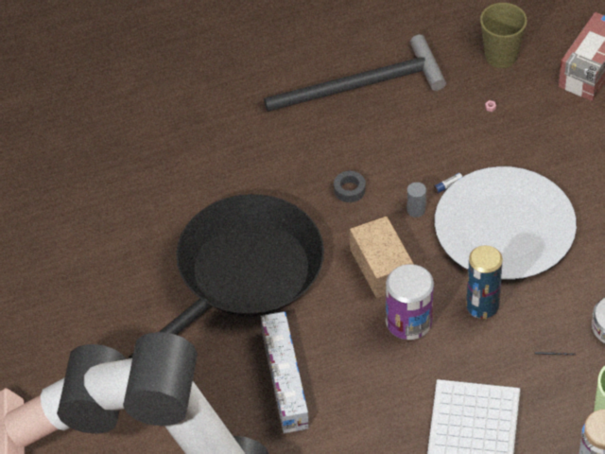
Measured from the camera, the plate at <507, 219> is 382 cm away.
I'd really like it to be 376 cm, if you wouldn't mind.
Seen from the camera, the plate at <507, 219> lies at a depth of 382 cm.
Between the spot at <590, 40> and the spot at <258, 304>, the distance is 76 cm.
